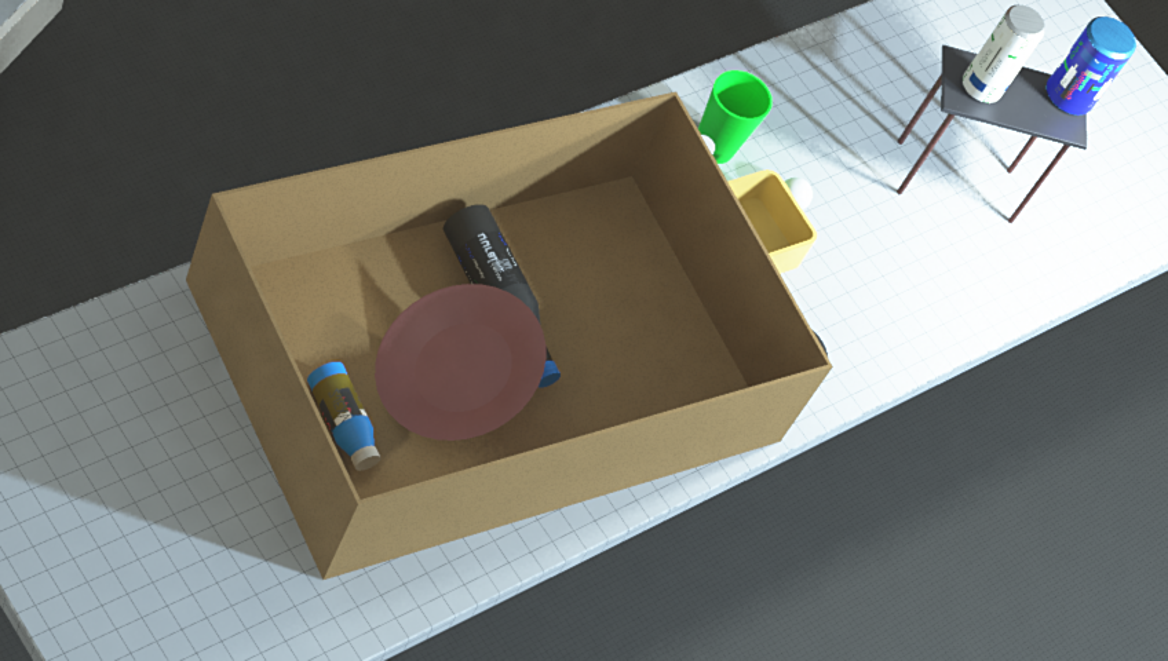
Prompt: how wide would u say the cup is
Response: 0.07 m

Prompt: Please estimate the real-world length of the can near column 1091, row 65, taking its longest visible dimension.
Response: 0.13 m

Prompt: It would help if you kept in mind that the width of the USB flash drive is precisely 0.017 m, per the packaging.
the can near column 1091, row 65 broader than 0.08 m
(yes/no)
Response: No

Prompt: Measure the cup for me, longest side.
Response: 0.1 m

